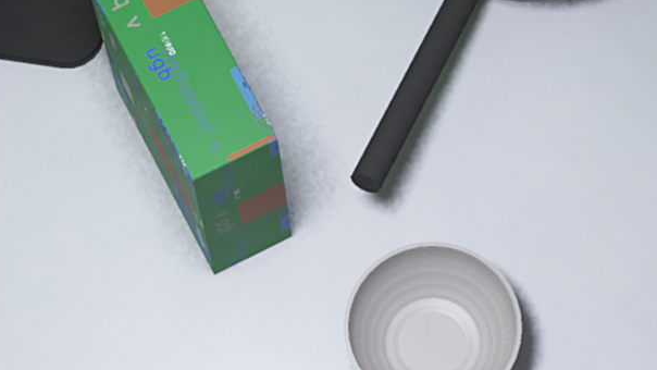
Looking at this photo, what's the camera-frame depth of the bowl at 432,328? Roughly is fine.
About 2.1 m
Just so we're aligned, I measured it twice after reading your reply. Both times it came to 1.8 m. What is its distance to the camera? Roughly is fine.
1.8 m
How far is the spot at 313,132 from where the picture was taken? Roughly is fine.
About 1.8 m
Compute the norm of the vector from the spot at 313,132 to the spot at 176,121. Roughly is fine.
About 0.2 m
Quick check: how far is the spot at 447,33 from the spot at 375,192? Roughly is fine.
About 0.1 m
